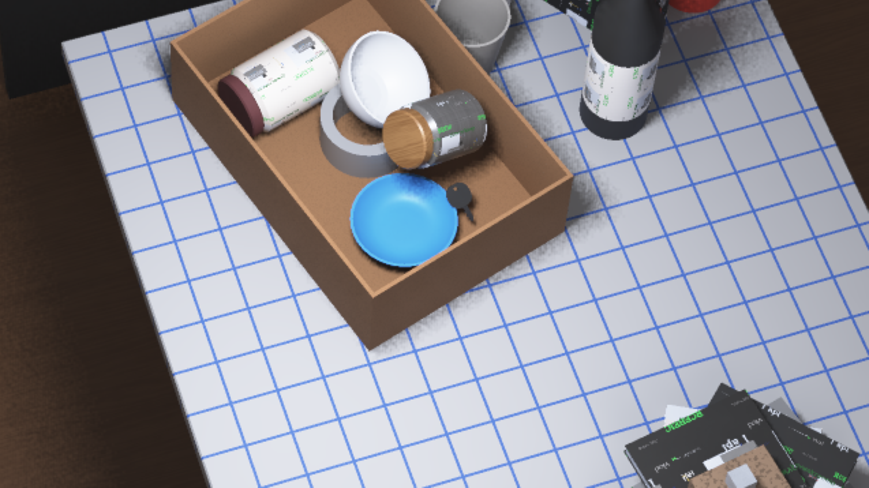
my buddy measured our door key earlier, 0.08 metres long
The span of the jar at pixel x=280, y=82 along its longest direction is 0.13 metres.
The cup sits 3.57 metres from the camera.
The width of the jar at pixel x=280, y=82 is 0.08 metres.
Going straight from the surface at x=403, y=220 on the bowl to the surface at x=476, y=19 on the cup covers 0.26 metres.
